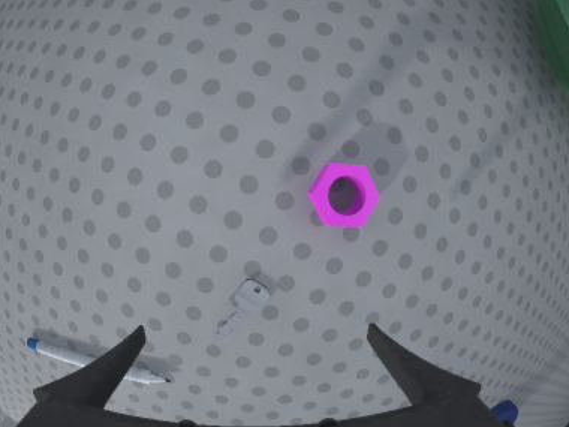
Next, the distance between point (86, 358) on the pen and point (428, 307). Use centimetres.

26.5 centimeters

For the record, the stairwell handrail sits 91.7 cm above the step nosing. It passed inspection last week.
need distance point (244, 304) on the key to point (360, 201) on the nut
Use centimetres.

9 centimeters

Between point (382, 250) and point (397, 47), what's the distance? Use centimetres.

13.4 centimeters

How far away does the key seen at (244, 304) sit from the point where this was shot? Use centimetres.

15.3 centimeters

